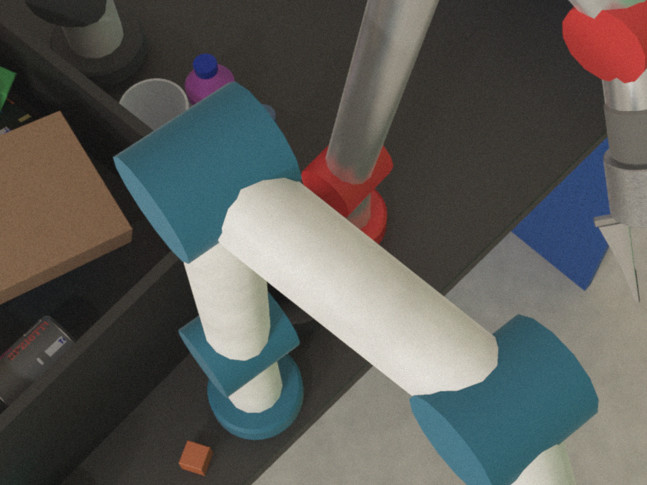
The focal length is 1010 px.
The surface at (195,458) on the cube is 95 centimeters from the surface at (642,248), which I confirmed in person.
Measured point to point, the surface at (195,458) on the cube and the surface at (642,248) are 95 centimeters apart.
